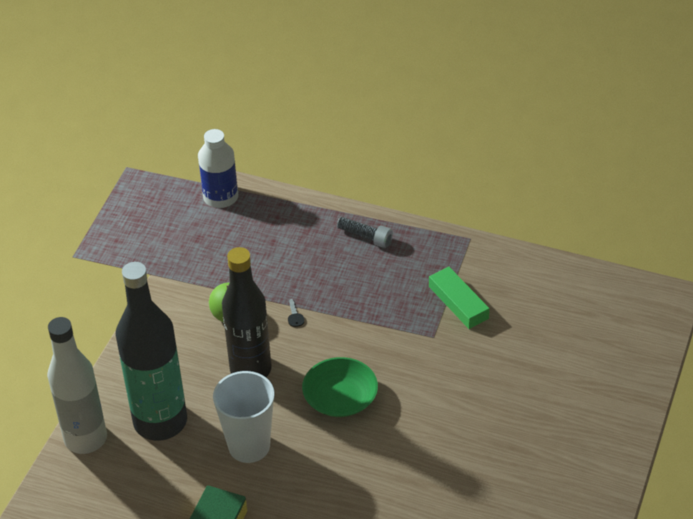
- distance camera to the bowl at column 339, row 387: 228 cm
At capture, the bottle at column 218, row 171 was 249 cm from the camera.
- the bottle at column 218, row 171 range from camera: 249 cm
